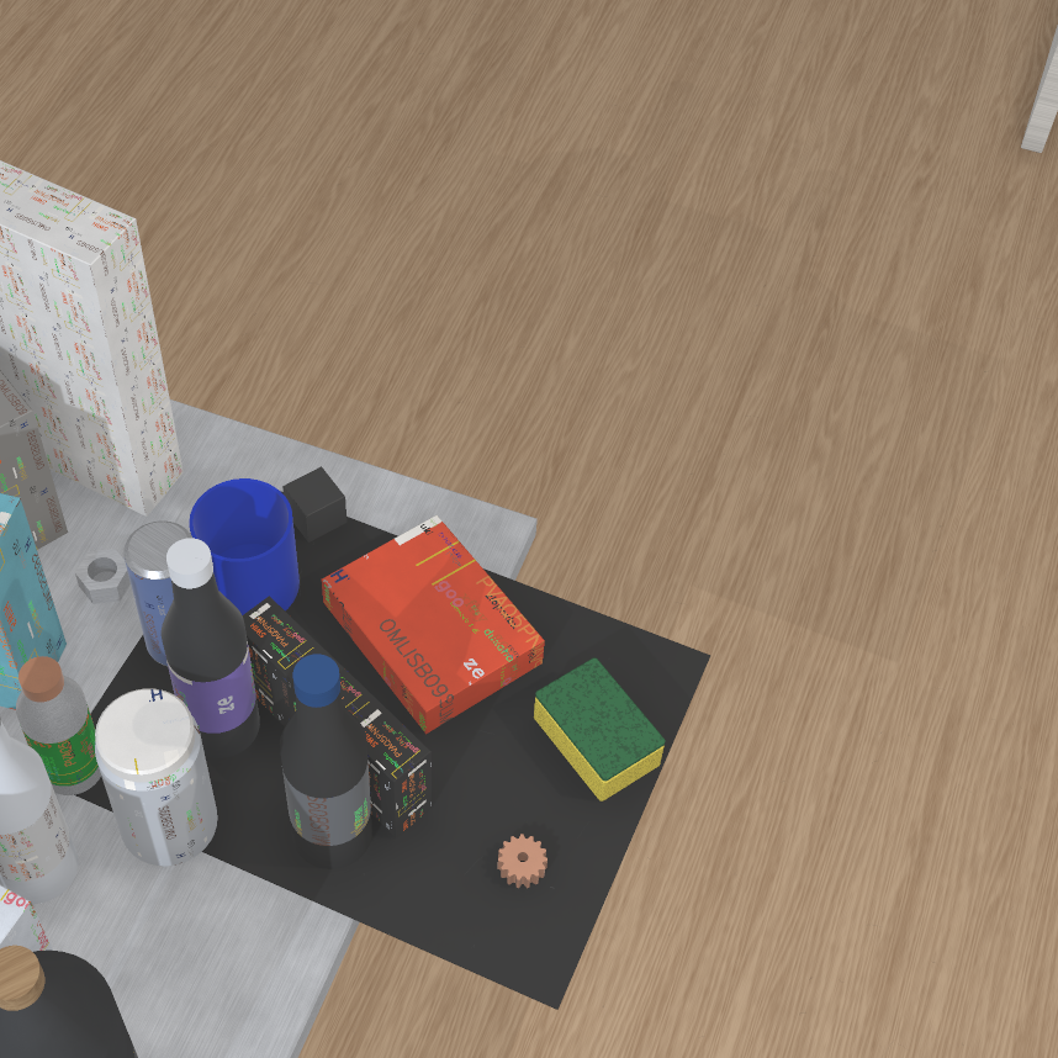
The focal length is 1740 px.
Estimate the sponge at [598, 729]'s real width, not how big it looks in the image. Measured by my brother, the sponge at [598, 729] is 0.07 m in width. 0.07 m wide.
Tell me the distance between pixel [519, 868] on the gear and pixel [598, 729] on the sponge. 0.13 m
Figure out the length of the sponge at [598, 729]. 0.1 m end to end.
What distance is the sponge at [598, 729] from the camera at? The camera is 1.38 m from the sponge at [598, 729].
